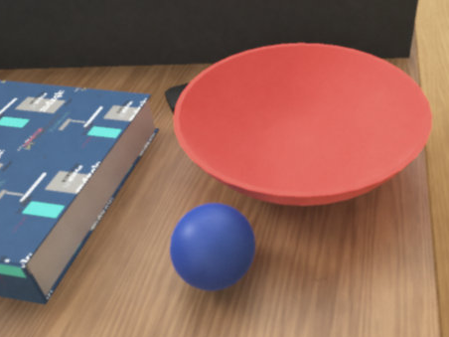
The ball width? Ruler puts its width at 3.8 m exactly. That 3.8 m doesn't fit this picture. I'd estimate 3.8 cm.
